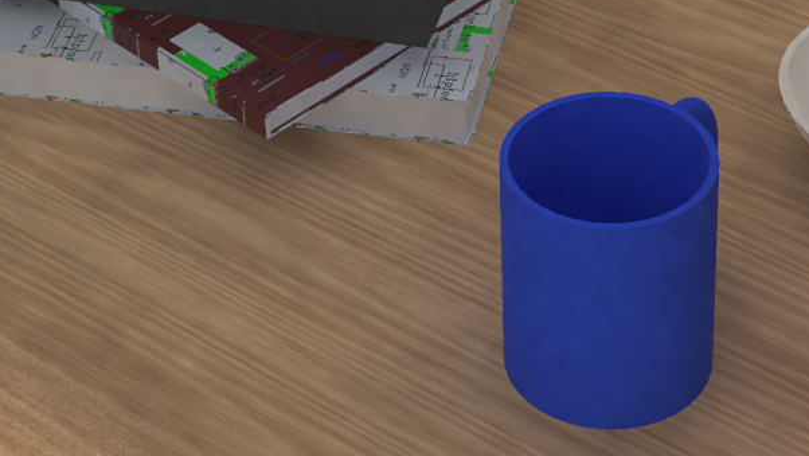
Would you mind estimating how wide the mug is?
About 7.2 cm
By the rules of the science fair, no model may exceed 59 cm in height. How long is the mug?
About 11.6 cm
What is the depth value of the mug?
About 94.2 cm
